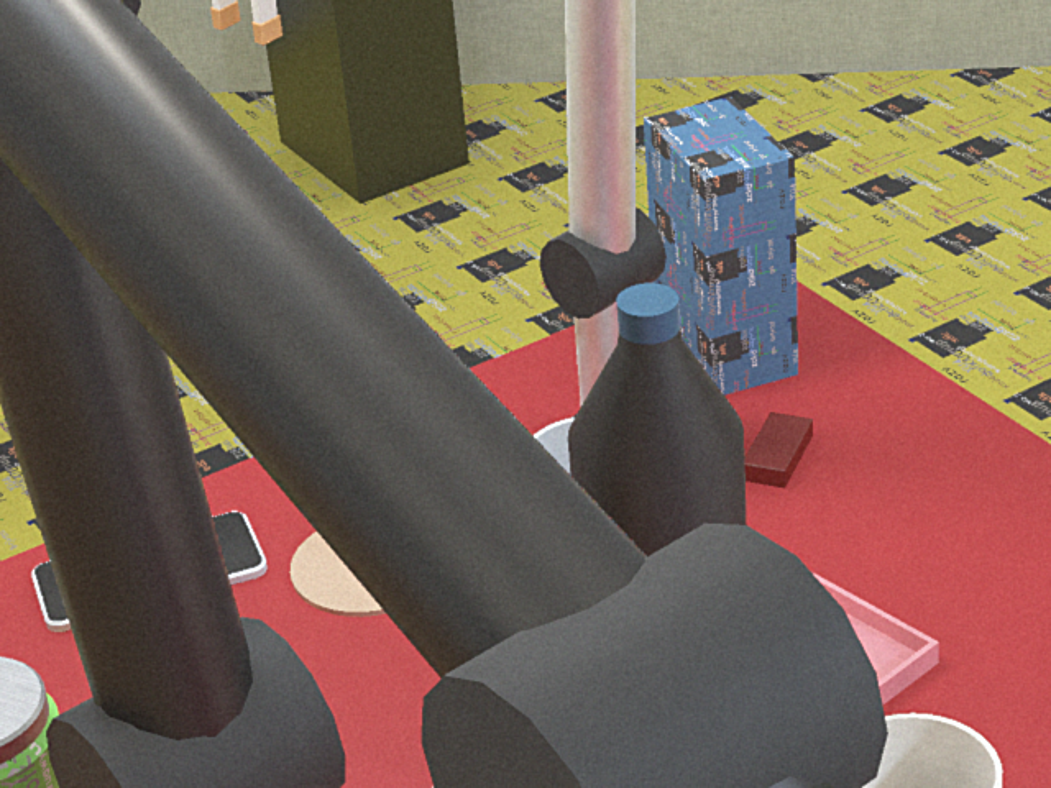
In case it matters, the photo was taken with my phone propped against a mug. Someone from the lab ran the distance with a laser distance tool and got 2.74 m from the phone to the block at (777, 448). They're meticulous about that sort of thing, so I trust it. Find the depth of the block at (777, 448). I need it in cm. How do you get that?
Depth ≈ 274.0 cm, as given
There's nothing to calculate: the depth is 274.0 cm.
